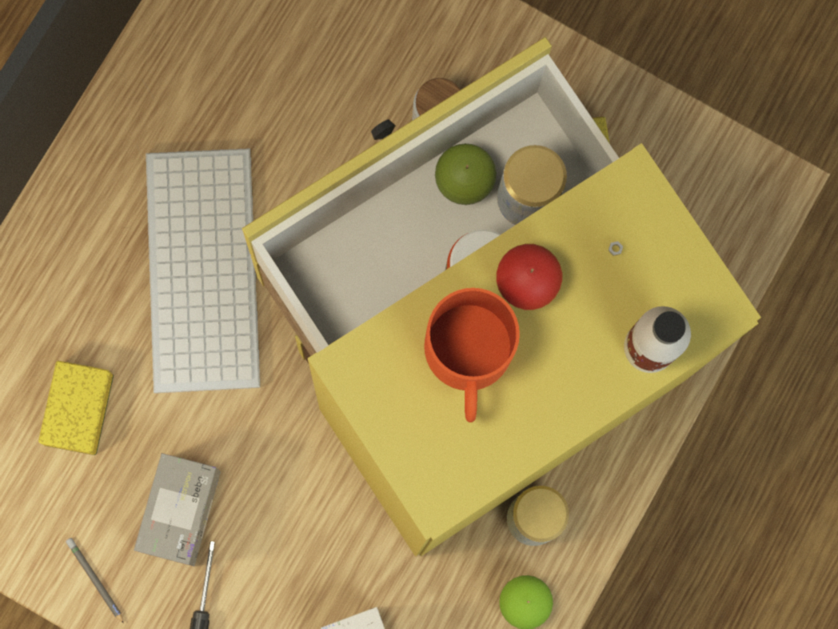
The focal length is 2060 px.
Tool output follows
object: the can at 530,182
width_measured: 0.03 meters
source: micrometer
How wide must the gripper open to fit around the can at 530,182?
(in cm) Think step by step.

Physical span ≈ 3.0 cm (from the question)
So the width is 3.0 cm.
